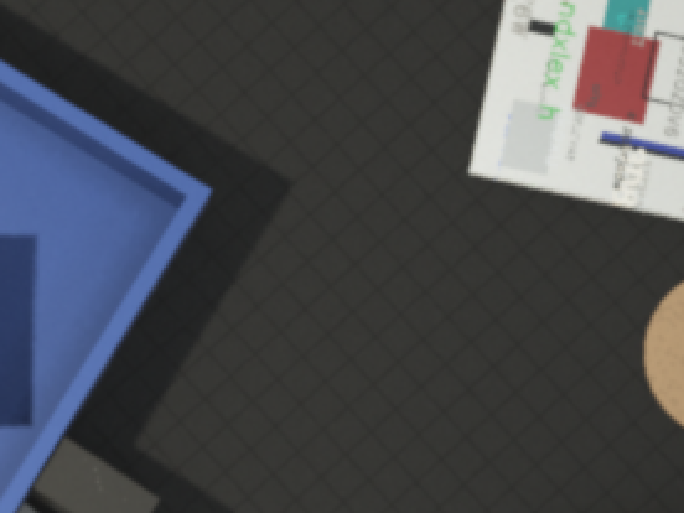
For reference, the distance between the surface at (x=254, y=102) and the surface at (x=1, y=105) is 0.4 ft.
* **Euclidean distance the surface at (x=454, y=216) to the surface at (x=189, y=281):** 0.4 ft.
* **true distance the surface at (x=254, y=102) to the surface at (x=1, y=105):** 0.4 ft.
